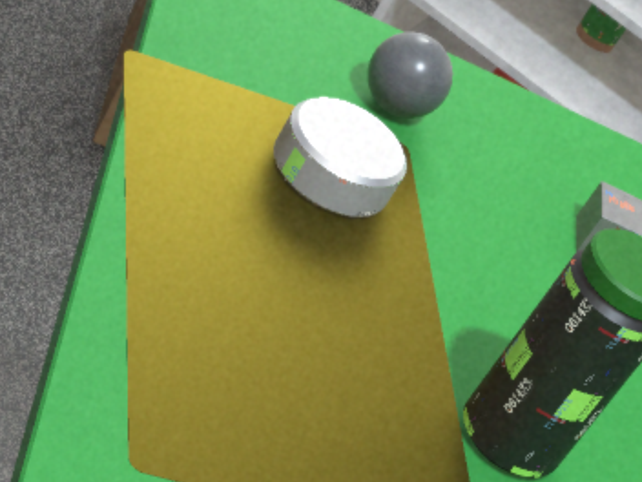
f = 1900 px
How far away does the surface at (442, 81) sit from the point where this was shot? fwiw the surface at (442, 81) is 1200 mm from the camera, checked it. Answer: 1200 mm.
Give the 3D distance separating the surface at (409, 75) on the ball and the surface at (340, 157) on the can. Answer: Around 112 mm.
